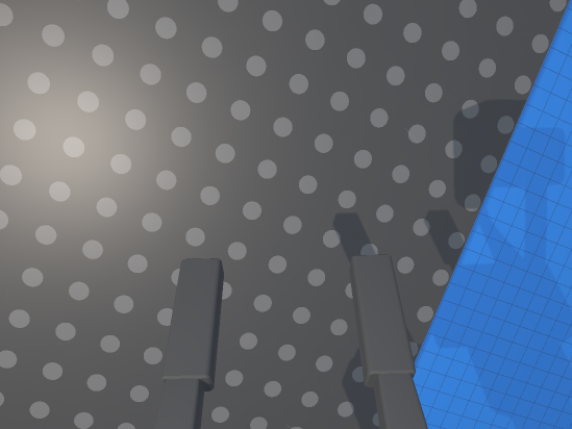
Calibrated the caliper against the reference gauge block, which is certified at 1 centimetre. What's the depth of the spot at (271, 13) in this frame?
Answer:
26.4 centimetres
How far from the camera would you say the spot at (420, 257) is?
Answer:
29.9 centimetres
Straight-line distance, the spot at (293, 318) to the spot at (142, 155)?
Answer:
13.9 centimetres
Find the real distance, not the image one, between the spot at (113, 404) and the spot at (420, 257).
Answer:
22.1 centimetres
